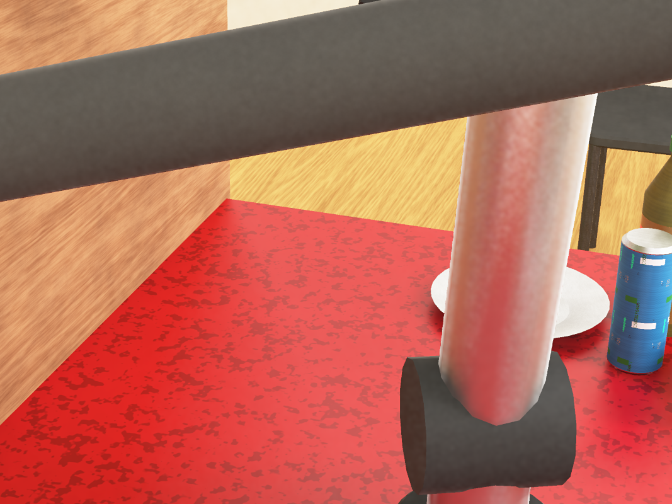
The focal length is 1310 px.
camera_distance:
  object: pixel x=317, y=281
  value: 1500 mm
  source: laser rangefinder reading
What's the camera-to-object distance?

Relative to the camera, pixel x=317, y=281 sits at a depth of 1500 mm.

